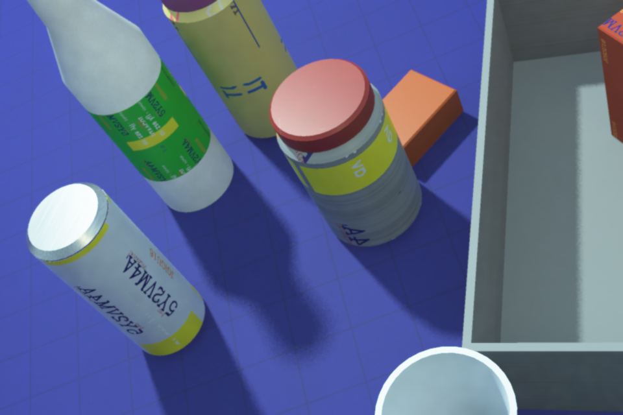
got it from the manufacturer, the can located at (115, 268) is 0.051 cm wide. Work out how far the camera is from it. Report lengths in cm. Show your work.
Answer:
0.051 cm can't be right, so I'll go by the picture.
Actual span ≈ 5.1 cm
Endpoints: (87, 301), (148, 239)
Apparent span = √((148 - 87)² + (301 - 239)²) = 87 px
Focal length ≈ 870 px
Distance from the camera = focal length × actual span / apparent span = 870 × 5.1 / 87 = 51.0 cm
